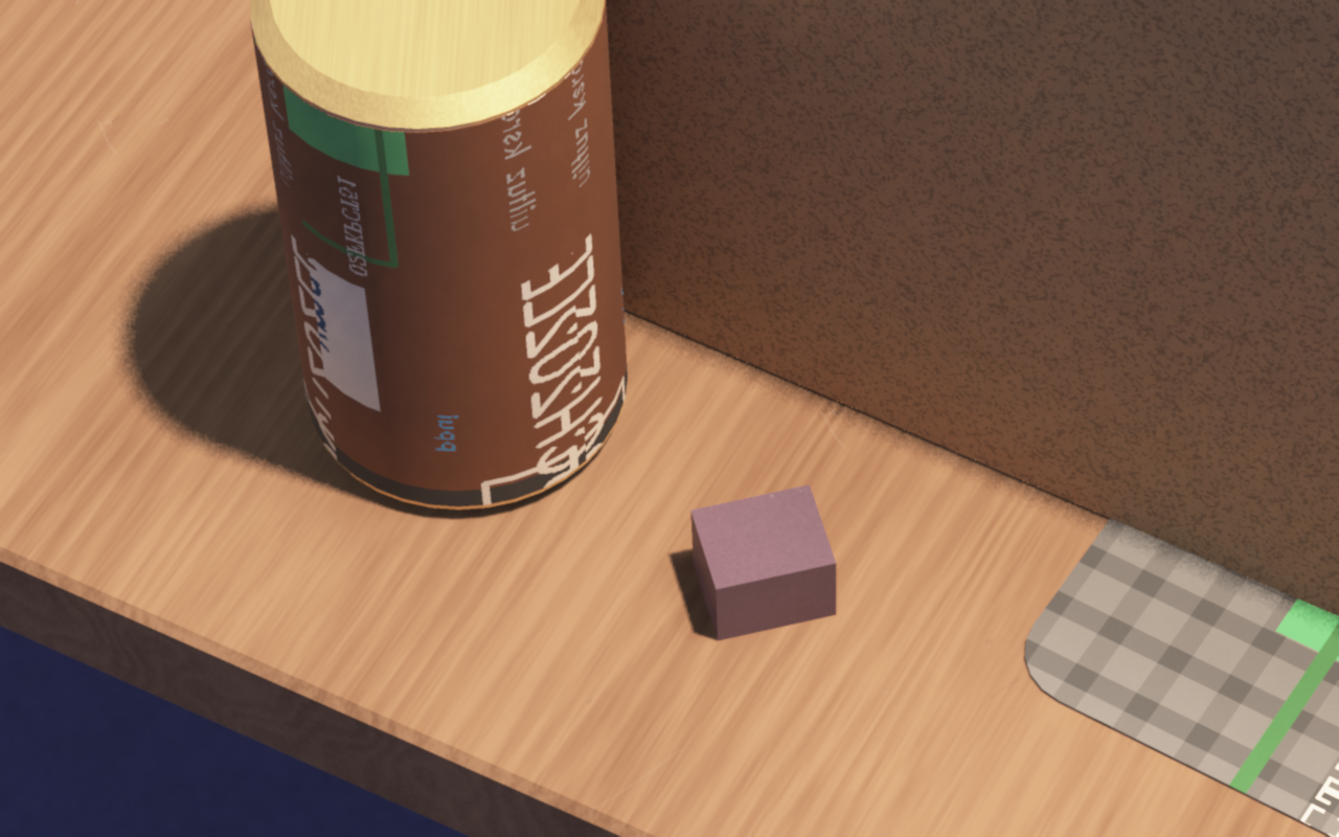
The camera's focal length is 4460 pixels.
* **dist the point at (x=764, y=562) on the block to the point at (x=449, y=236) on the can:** 3.7 in
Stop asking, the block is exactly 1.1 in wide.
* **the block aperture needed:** 1.1 in
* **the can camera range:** 34.3 in
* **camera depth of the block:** 35.9 in
